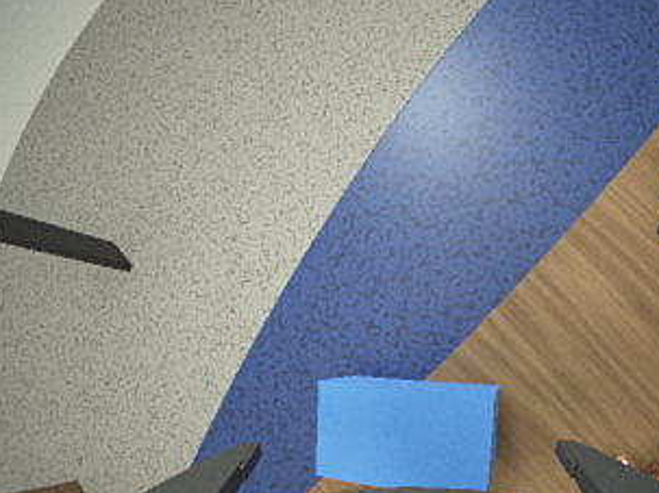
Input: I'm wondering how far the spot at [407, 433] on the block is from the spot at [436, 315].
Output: 6 cm
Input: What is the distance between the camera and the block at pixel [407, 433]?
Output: 13.3 cm
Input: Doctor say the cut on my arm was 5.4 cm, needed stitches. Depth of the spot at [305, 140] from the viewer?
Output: 145.5 cm
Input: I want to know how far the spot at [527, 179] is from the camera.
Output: 17.2 cm
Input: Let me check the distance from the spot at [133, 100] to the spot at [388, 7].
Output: 150.2 cm
